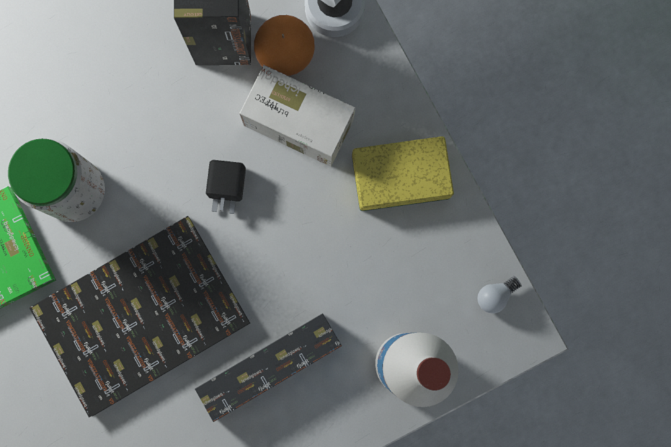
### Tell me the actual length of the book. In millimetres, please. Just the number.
224

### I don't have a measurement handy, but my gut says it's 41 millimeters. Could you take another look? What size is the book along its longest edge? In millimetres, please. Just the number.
224

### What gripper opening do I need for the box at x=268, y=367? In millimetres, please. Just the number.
45

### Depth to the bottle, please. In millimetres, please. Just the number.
926

